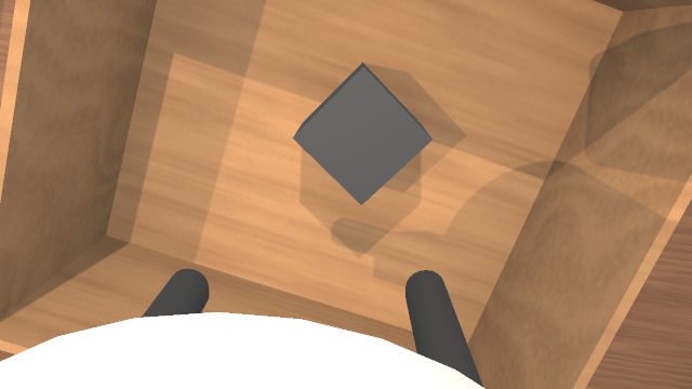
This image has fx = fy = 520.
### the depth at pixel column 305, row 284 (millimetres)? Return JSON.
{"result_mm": 214}

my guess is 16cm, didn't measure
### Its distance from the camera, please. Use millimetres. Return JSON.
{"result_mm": 214}

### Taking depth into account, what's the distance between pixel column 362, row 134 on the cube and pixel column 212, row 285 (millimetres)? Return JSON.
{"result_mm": 87}

